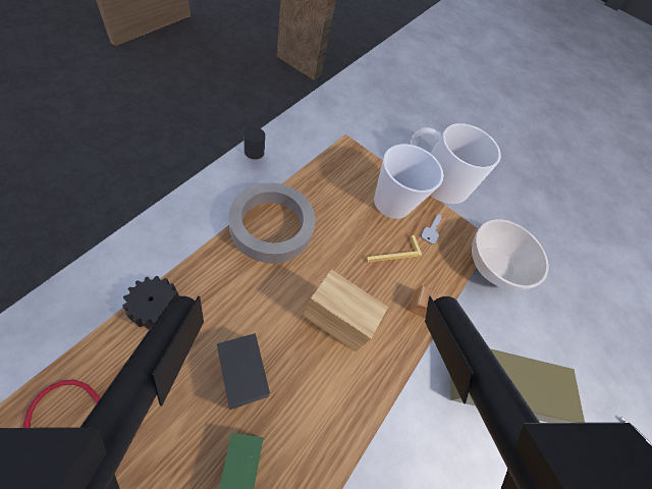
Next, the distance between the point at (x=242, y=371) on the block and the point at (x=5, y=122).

Roughly 164.5 cm.

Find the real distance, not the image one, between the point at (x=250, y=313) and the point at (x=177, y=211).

Roughly 16.2 cm.

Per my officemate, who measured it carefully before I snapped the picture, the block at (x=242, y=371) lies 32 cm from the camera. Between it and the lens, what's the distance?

32 cm.

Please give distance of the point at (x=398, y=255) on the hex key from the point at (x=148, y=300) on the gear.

Roughly 30 cm.

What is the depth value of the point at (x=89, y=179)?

Roughly 127.7 cm.

